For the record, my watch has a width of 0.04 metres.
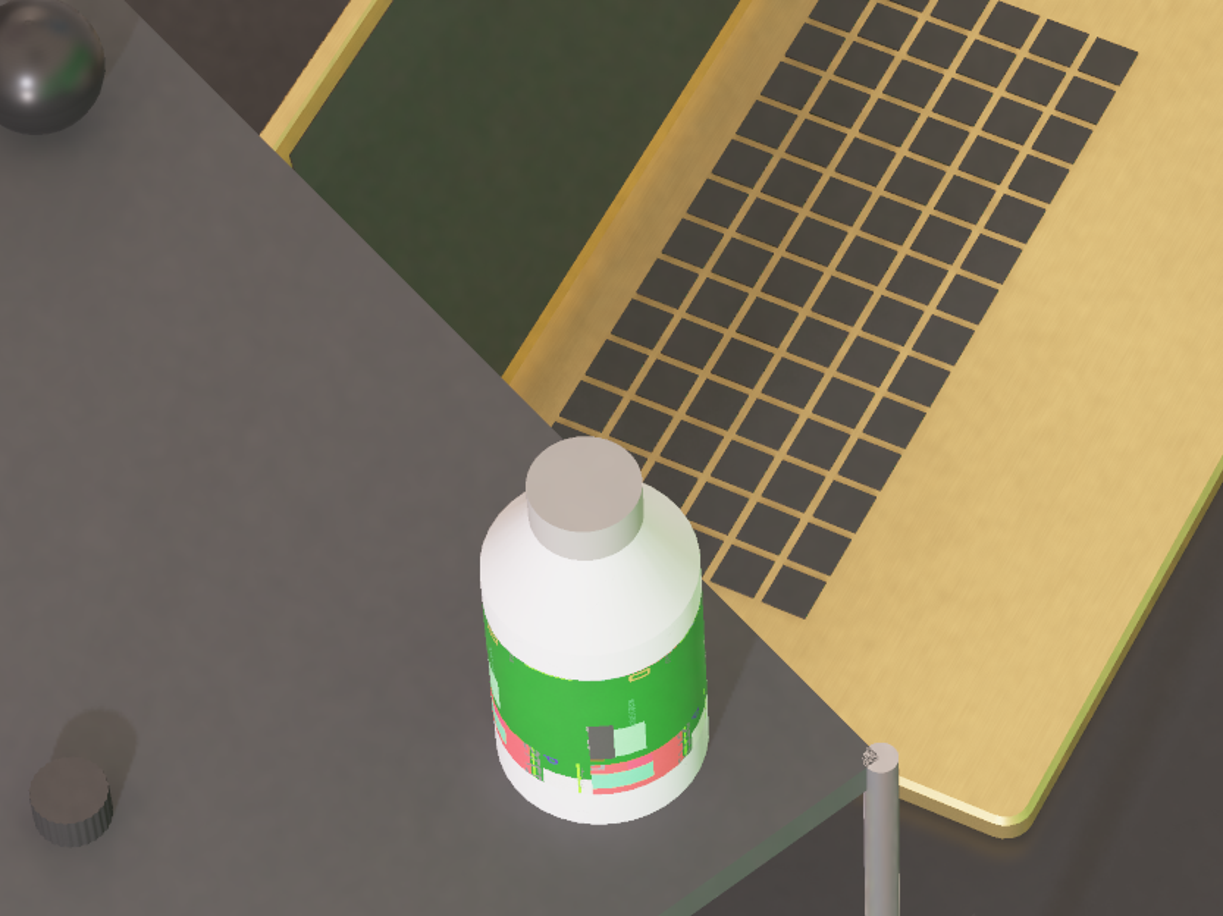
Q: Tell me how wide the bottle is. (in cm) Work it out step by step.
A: Depth ≈ 176.0 cm
Opposite edges: (487, 636), (702, 623)
Size in pixels = √((702 − 487)² + (636 − 623)²) = 215 px
Focal length ≈ 6740 px
True size = depth × size in pixels / focal length = 176.0 × 215 / 6740 = 5.6 cm
